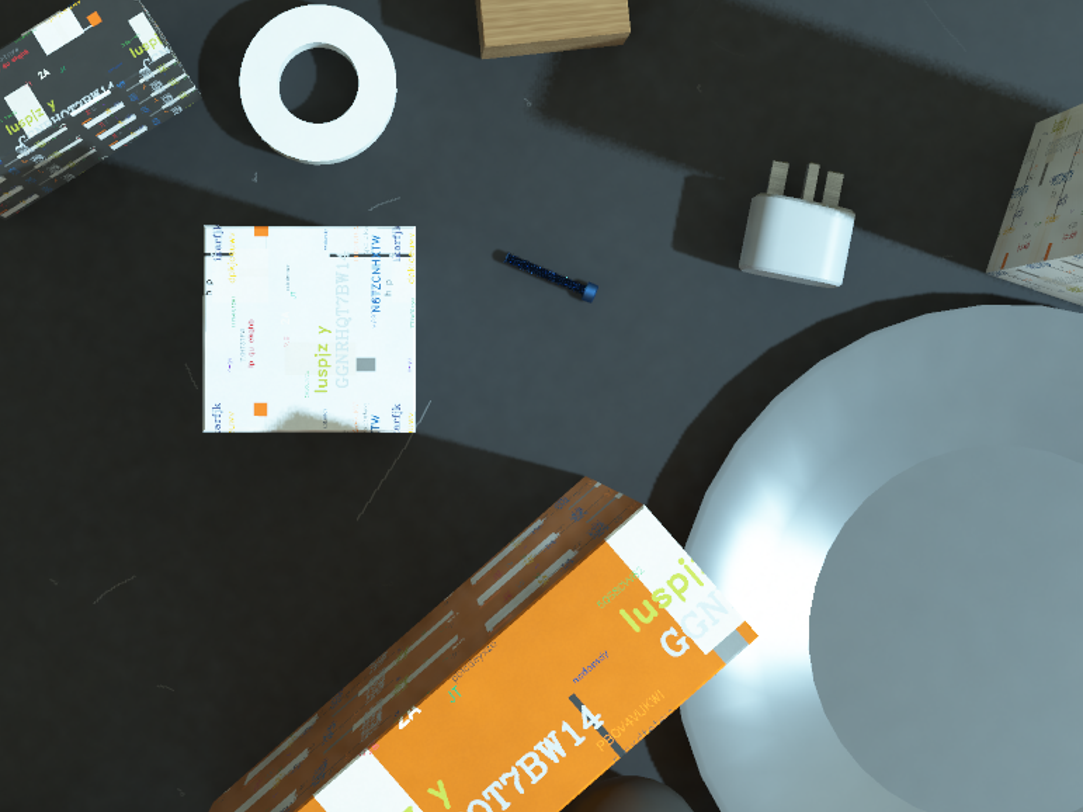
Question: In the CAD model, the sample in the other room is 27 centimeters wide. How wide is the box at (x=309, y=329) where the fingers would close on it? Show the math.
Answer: Distance from the camera ≈ 104.1 cm
Endpoints: (204, 329), (415, 329)
Span in pixels = 415 − 204 = 211 px
Focal length ≈ 3120 px
Real span = distance from the camera × span in pixels ÷ focal length = 104.1 × 211 ÷ 3120 = 7.0 cm
